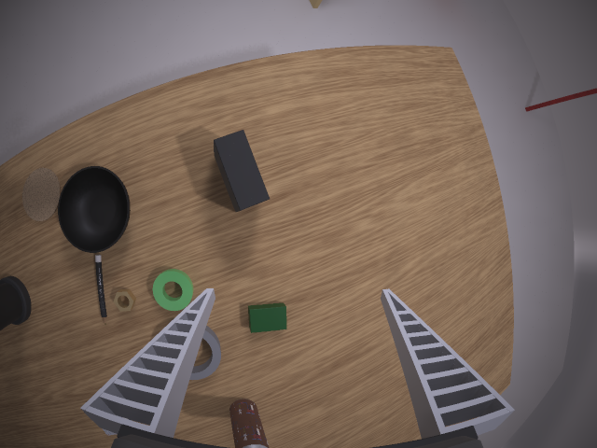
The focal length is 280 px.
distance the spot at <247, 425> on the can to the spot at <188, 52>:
1.62 m.
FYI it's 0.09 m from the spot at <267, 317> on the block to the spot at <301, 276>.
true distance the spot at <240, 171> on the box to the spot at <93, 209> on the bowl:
0.25 m.
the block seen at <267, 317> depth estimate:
0.42 m.
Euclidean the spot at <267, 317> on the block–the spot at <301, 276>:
0.09 m.
